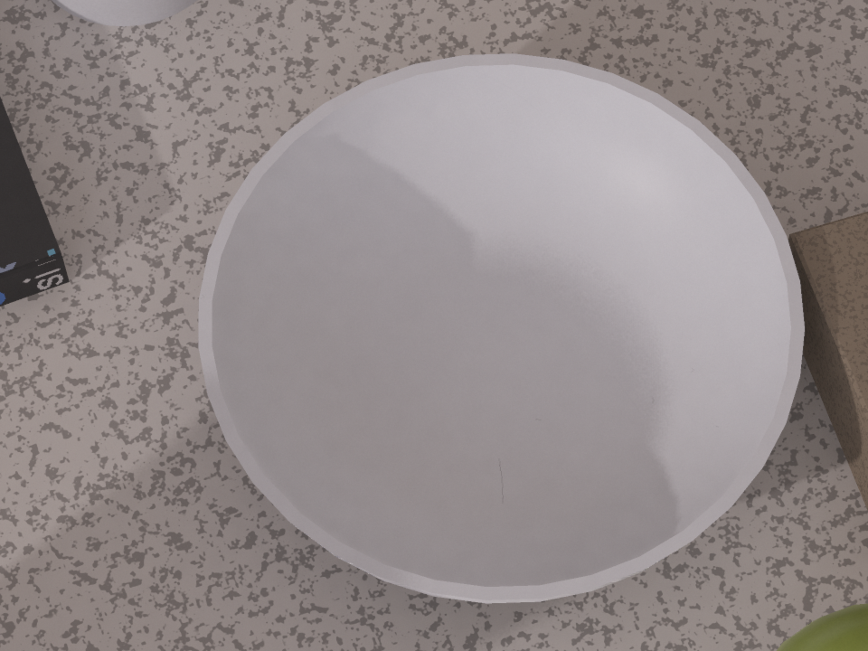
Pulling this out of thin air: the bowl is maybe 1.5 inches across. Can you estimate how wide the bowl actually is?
5.3 inches

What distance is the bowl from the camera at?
26 inches

